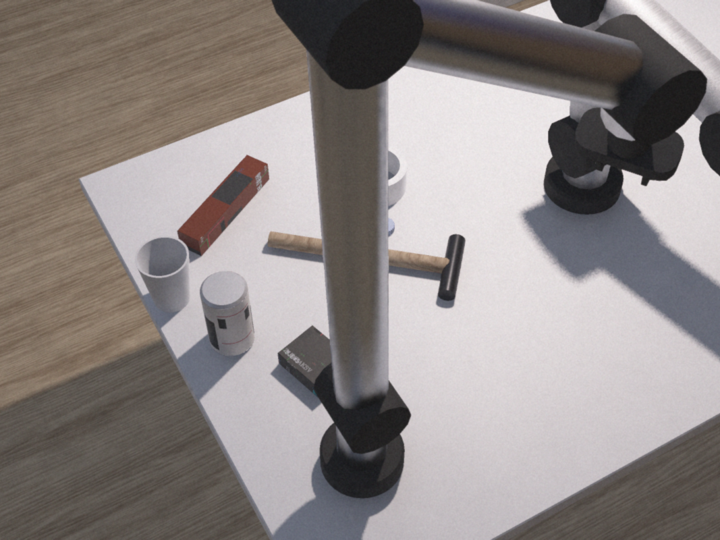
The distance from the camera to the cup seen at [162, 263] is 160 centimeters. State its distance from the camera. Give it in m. 1.6m
